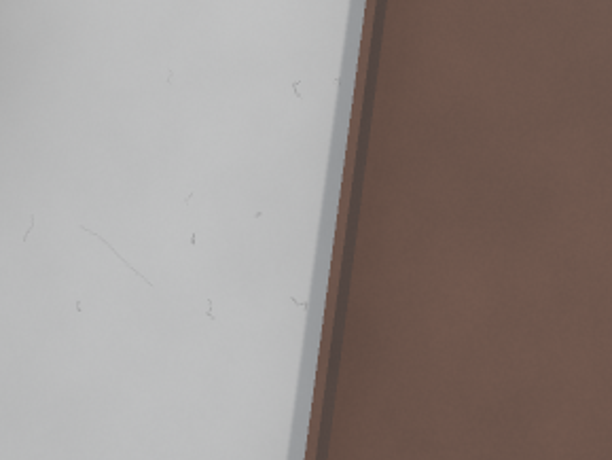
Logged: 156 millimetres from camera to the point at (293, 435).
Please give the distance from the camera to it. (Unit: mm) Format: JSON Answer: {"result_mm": 156}
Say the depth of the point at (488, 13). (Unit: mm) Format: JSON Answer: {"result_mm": 154}
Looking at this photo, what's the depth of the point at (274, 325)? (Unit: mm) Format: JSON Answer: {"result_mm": 159}
